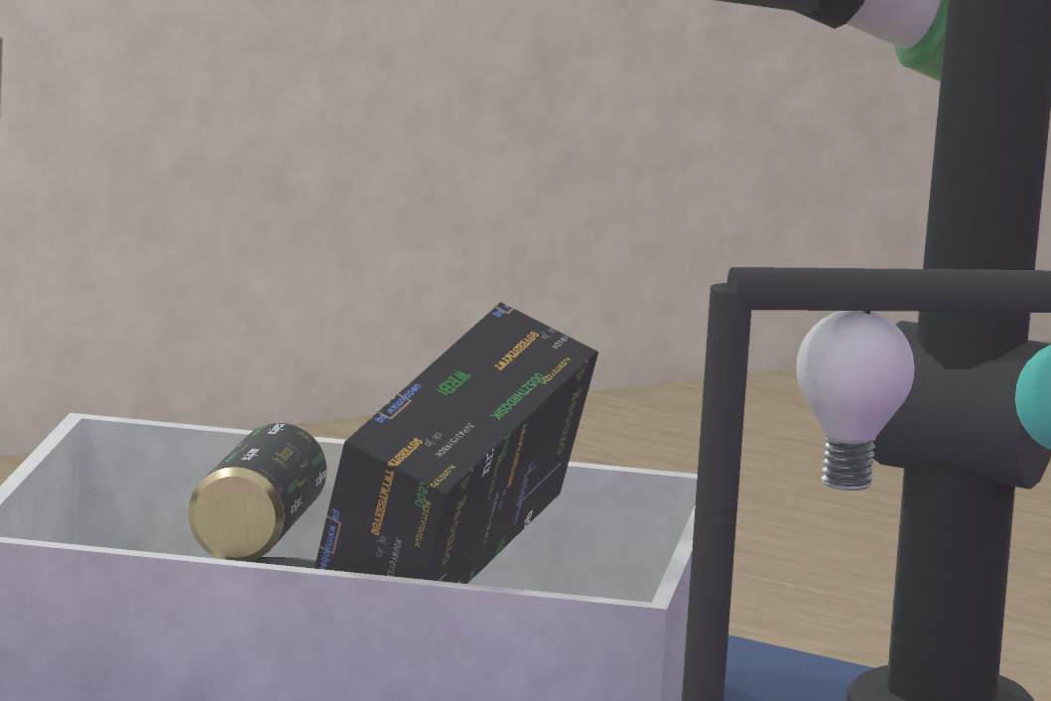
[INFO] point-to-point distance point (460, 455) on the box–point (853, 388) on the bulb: 26 cm
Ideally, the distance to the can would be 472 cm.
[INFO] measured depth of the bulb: 245 cm
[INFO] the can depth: 270 cm
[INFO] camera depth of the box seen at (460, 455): 261 cm
